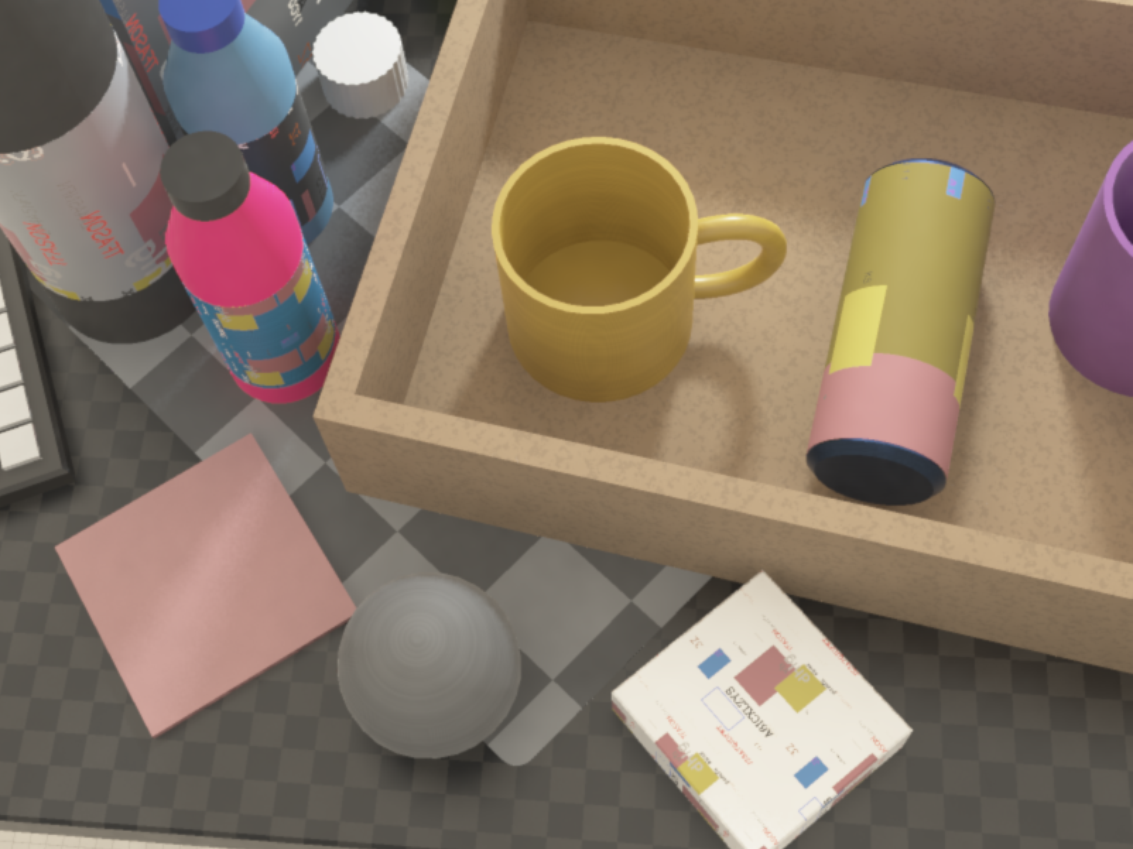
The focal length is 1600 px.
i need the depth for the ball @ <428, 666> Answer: 22.2 inches
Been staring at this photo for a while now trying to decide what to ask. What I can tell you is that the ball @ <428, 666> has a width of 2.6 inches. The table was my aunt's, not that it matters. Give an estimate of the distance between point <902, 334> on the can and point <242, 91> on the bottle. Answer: 10.6 inches
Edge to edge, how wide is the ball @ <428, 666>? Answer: 2.6 inches
